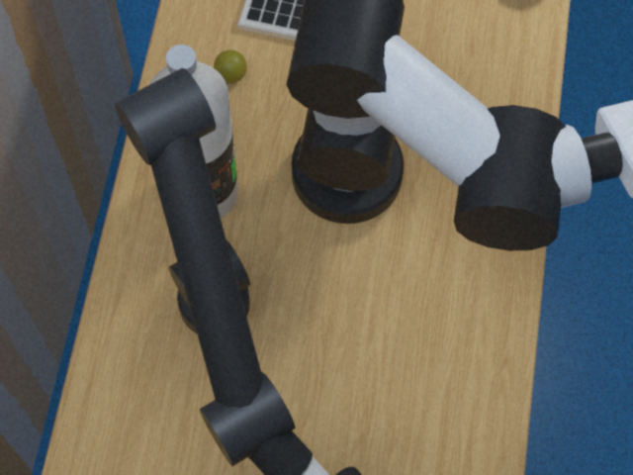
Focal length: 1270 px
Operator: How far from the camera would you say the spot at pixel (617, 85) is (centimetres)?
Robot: About 259 centimetres
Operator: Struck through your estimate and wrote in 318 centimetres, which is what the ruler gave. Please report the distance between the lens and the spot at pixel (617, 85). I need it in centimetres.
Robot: 318 centimetres
